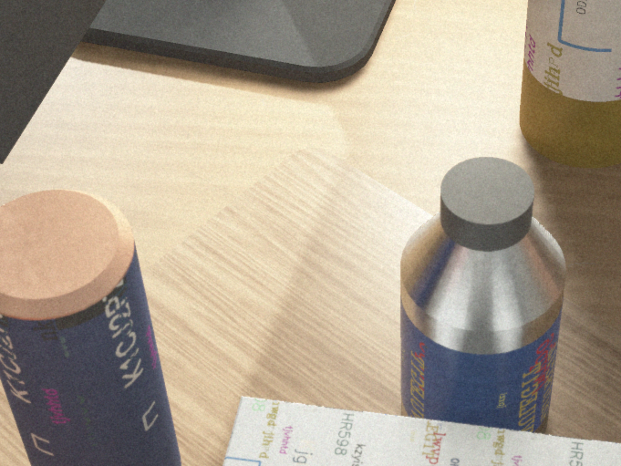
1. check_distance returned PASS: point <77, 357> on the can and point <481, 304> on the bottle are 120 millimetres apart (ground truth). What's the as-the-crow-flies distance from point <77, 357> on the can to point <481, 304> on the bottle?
120 millimetres
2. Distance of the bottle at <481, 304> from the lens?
435 millimetres
